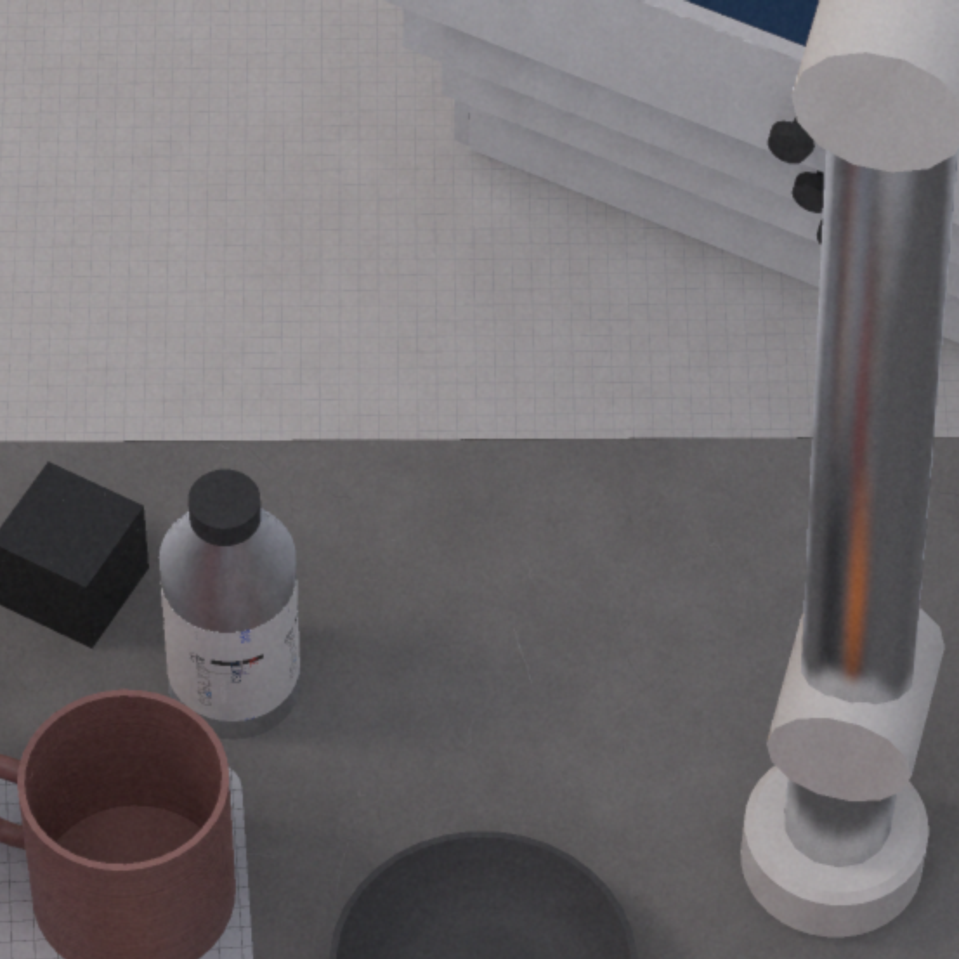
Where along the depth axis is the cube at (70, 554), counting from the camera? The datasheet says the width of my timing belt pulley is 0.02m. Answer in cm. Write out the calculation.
Physical size ≈ 6.8 cm
Endpoints: (4, 523), (136, 586)
Apparent size = √((136 - 4)² + (586 - 523)²) = 146 px
Focal length ≈ 4770 px
Distance from the camera = focal length × physical size / apparent size = 4770 × 6.8 / 146 = 222.2 cm
